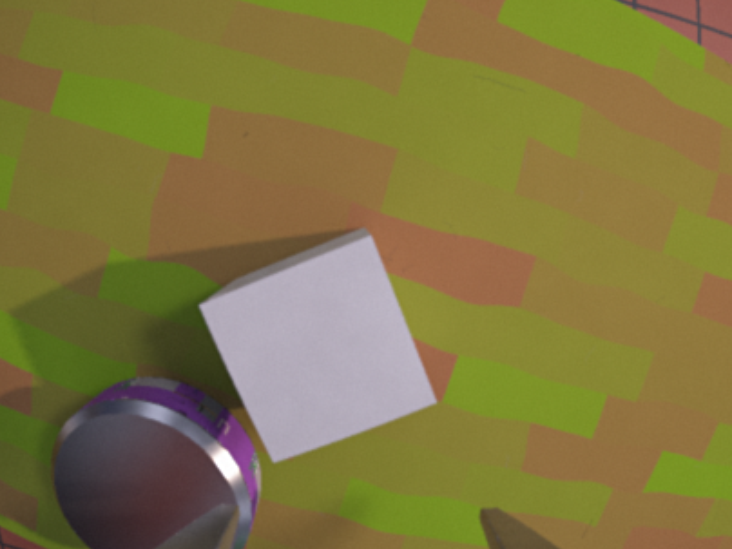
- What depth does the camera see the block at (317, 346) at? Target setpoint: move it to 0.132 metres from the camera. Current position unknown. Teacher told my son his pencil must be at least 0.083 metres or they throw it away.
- That's 0.154 metres.
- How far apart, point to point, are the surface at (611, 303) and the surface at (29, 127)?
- The distance is about 0.26 metres.
